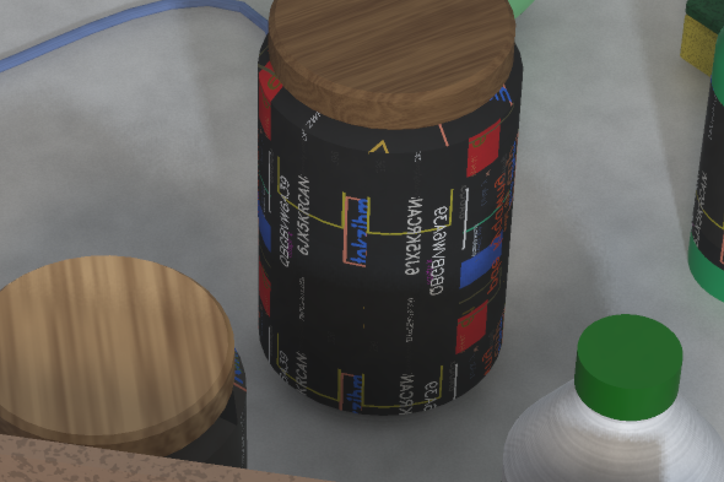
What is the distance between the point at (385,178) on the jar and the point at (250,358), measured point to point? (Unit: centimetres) 12.7 centimetres
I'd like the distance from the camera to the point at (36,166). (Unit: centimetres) 112.5 centimetres
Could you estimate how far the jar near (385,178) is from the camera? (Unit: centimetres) 95.1 centimetres
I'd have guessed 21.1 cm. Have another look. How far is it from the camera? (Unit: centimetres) 95.1 centimetres
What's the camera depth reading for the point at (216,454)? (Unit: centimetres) 91.4 centimetres
